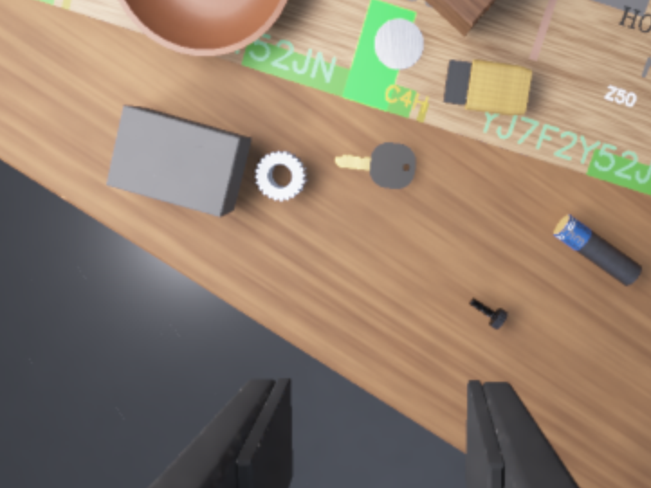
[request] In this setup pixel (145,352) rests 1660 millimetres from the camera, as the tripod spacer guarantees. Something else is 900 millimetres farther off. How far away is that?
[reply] That would be 2560 millimetres.
